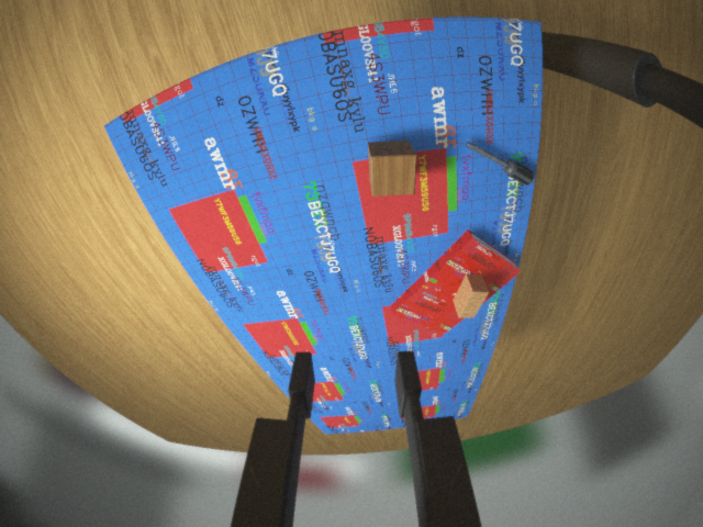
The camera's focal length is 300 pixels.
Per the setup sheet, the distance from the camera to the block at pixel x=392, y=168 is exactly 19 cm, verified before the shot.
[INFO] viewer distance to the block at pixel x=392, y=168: 19 cm
